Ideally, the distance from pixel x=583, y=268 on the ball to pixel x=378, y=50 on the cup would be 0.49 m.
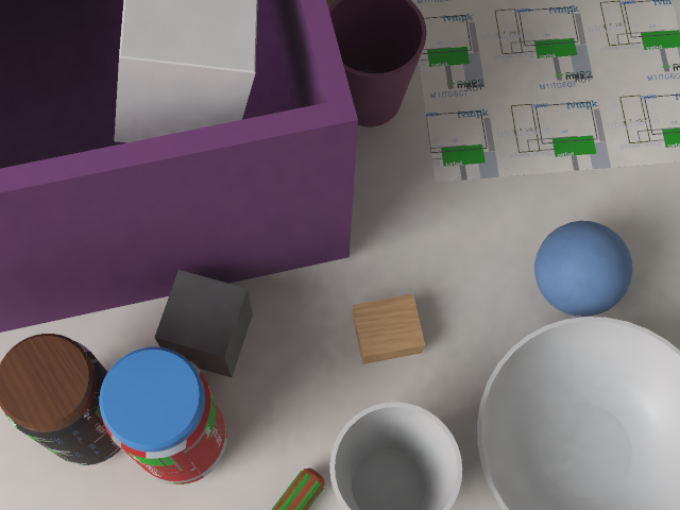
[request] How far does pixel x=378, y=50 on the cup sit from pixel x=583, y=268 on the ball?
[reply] Approximately 0.23 m
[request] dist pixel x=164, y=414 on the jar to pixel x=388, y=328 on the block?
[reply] Approximately 0.196 m
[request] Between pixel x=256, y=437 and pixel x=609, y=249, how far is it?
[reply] Approximately 0.271 m
